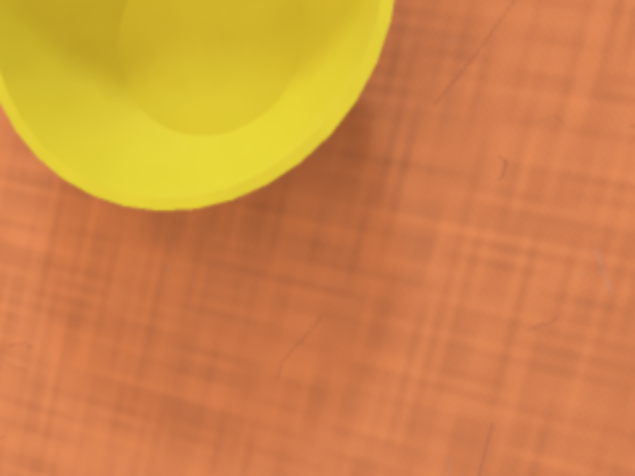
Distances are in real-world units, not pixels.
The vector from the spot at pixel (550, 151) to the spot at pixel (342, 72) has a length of 5.8 cm.
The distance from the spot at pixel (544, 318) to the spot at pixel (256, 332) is 7.7 cm.
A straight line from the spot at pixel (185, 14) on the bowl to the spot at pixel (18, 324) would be 10.5 cm long.
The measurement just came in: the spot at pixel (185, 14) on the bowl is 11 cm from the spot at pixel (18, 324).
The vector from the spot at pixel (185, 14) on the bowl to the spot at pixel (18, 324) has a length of 11 cm.
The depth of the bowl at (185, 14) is 21.1 cm.
